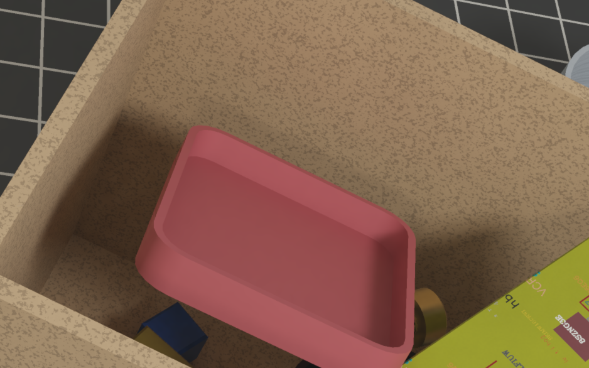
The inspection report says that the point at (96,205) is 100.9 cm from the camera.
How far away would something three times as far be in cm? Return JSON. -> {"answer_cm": 302.7}
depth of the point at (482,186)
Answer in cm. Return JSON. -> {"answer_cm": 89}
